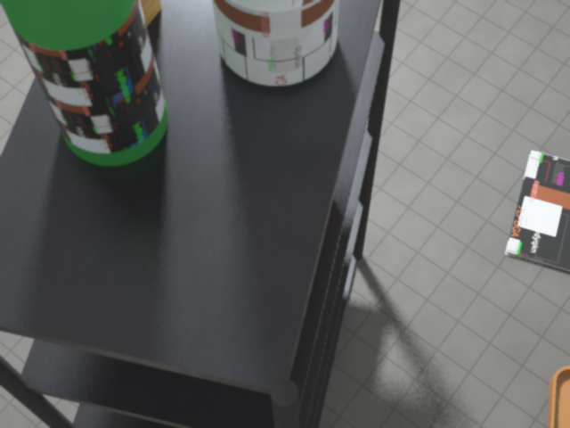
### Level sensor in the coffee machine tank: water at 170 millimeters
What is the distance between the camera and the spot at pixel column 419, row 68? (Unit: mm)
~1298 mm

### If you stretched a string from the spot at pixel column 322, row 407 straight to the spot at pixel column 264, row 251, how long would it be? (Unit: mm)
~622 mm

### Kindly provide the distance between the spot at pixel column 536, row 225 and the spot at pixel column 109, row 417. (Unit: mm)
~655 mm

